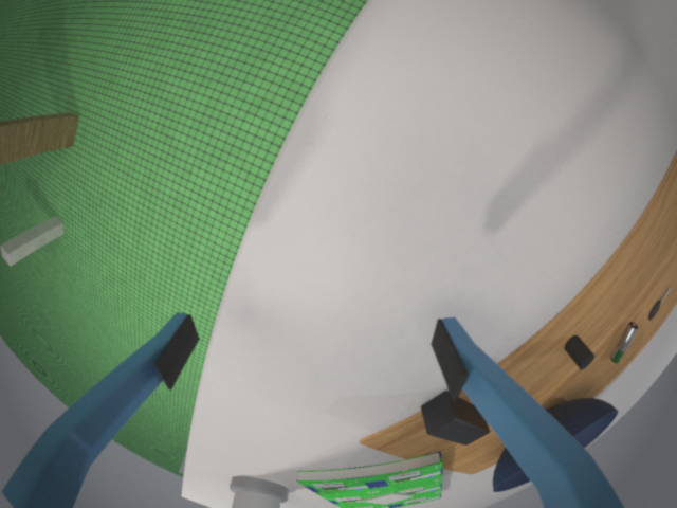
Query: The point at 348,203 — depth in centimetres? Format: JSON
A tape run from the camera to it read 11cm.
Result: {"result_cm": 11}
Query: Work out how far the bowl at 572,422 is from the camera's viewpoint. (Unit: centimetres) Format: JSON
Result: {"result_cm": 14.1}
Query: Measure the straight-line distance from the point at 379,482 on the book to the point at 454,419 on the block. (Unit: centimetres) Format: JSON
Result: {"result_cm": 17.7}
